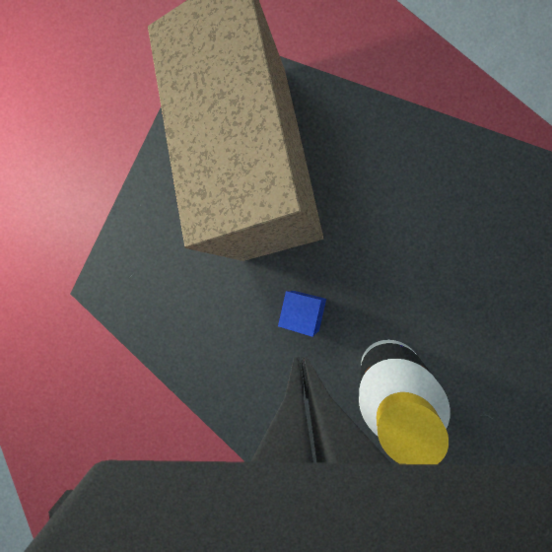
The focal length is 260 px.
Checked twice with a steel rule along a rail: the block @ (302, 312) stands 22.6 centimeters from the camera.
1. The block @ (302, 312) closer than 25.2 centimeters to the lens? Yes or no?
Yes
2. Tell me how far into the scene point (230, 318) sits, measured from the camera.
28.3 centimeters
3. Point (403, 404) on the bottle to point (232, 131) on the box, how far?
19.2 centimeters
